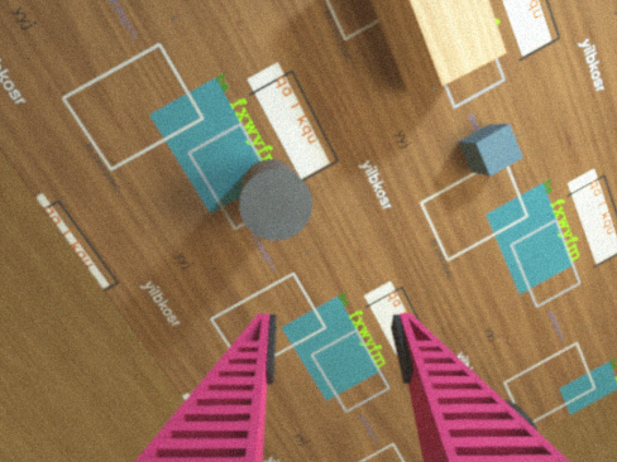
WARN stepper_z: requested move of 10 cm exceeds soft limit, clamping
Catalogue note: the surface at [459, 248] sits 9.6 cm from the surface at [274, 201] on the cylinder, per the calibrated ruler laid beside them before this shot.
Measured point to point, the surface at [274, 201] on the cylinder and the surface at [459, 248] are 9.6 cm apart.
